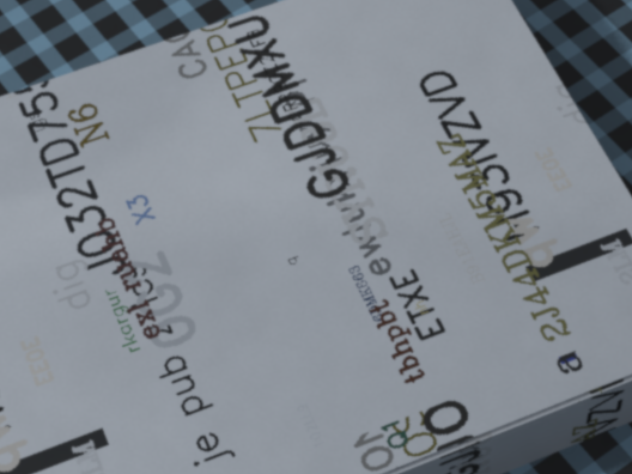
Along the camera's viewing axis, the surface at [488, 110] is 42cm out.
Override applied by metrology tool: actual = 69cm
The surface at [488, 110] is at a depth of 69cm.
